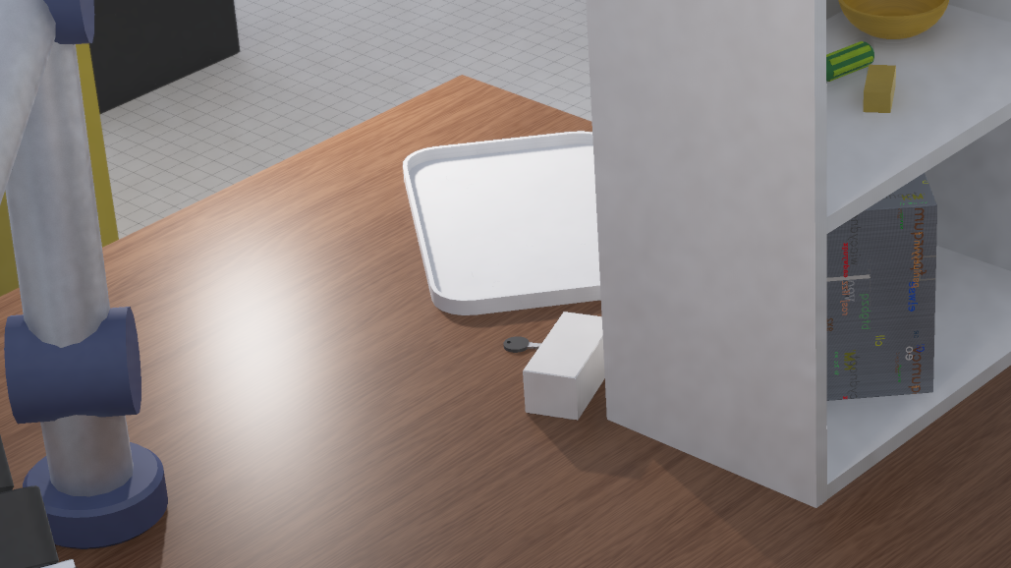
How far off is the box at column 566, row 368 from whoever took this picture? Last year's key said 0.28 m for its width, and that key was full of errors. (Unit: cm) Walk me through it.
Actual size ≈ 6.2 cm
Endpoints: (530, 360), (603, 370)
Apparent size = √((603 − 530)² + (370 − 360)²) = 74 px
Focal length ≈ 2750 px
Distance from the camera = focal length × actual size / apparent size = 2750 × 6.2 / 74 = 230.4 cm
